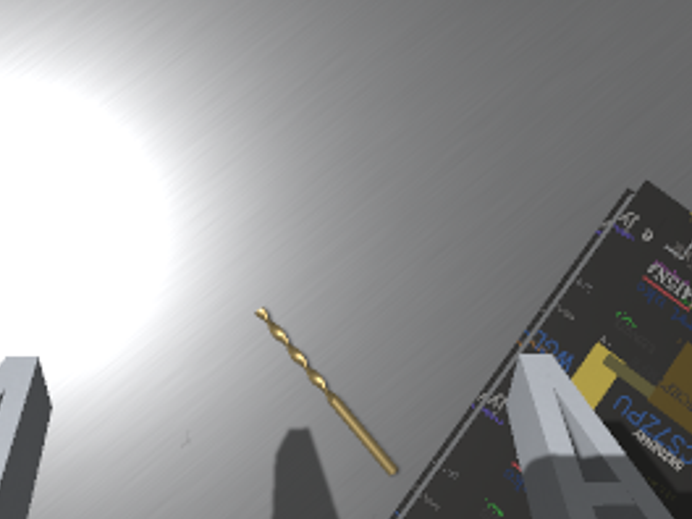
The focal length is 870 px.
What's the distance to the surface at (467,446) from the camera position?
242 millimeters.
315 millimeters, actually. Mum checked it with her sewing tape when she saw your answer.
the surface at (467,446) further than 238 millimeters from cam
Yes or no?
Yes.
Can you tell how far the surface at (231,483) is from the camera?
325 millimeters.
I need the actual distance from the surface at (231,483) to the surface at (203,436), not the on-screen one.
20 millimeters.
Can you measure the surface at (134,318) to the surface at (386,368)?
98 millimeters.
